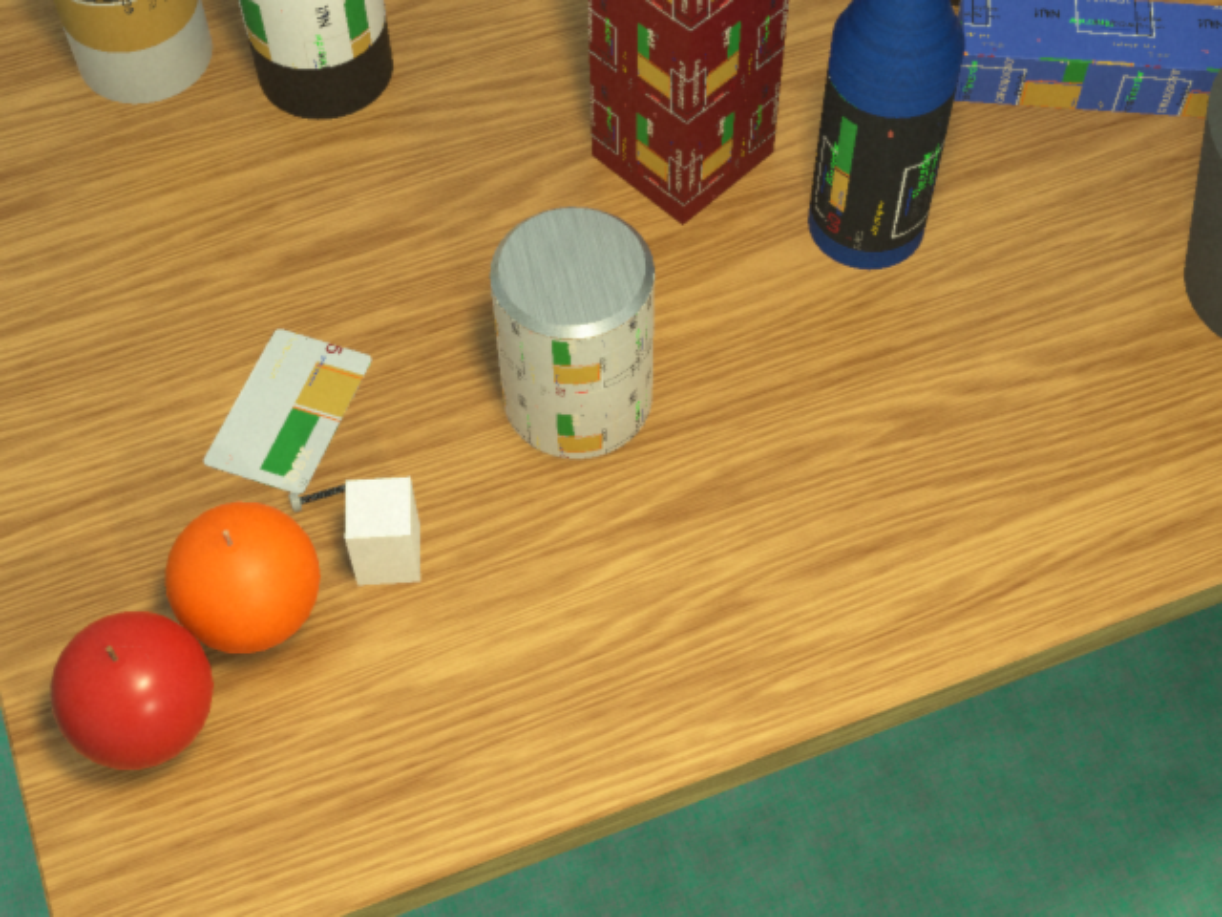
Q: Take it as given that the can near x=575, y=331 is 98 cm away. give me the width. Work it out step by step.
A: Depth = 98.0 cm, as given
Endpoints: (497, 332), (652, 332)
Size in pixels = 652 − 497 = 155 px
Focal length ≈ 1820 px
Real size = depth × size in pixels ÷ focal length = 98.0 × 155 ÷ 1820 = 8.3 cm
